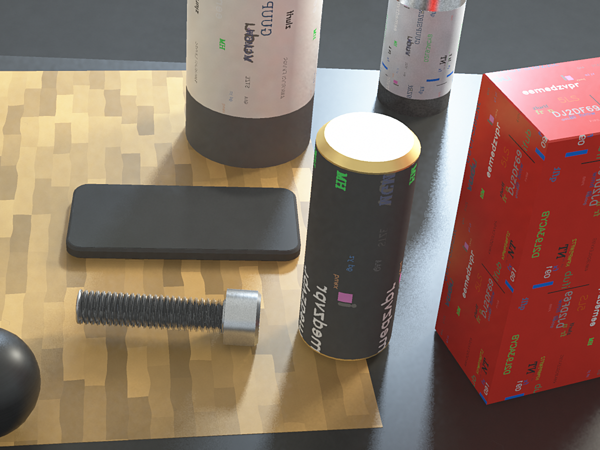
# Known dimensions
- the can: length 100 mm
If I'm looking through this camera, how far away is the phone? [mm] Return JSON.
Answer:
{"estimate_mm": 528}
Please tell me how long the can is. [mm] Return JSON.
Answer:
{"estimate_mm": 100}
